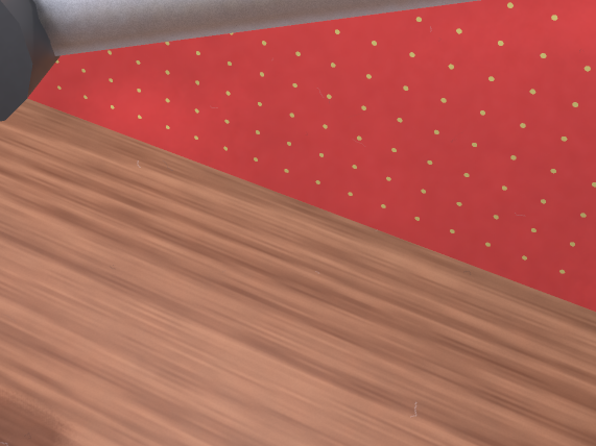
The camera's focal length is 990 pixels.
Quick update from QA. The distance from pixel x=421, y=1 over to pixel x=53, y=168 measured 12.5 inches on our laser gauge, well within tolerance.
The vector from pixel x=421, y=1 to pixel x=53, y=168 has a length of 12.5 inches.
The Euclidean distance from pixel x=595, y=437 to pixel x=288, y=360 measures 5.2 inches.
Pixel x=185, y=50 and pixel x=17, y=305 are 5.9 inches apart.
